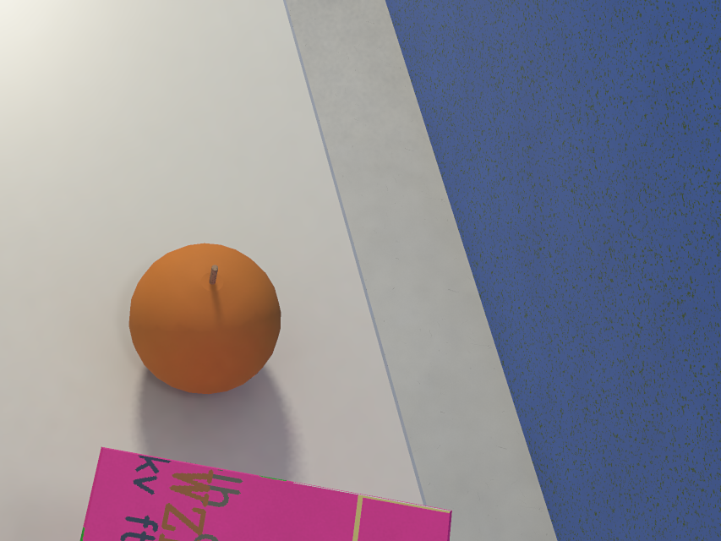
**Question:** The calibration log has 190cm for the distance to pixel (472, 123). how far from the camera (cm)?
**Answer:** 190cm

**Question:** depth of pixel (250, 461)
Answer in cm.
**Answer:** approximately 86.1cm

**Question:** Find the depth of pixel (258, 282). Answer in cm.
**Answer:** approximately 84.3cm

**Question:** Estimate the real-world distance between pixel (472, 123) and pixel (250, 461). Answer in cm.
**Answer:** approximately 109cm

